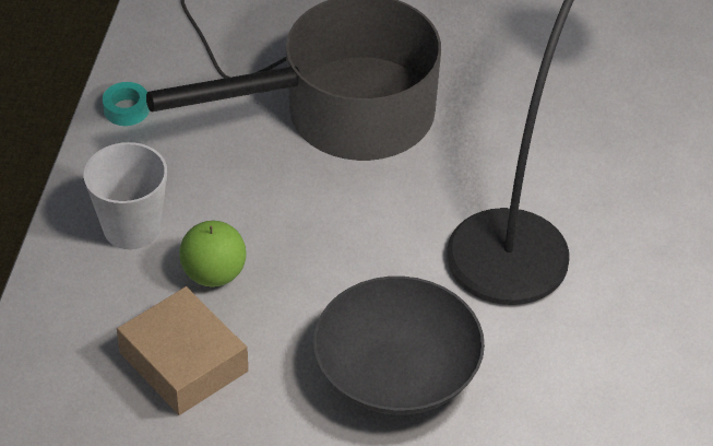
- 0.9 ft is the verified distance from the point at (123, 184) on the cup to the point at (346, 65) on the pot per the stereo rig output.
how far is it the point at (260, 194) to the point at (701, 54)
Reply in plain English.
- Straight line: 1.5 ft.
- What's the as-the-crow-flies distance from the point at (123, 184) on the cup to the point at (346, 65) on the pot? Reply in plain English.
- I get 0.9 ft.
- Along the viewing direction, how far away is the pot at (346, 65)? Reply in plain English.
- 6 ft from the camera.
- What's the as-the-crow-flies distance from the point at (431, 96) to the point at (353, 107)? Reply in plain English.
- Straight line: 0.3 ft.
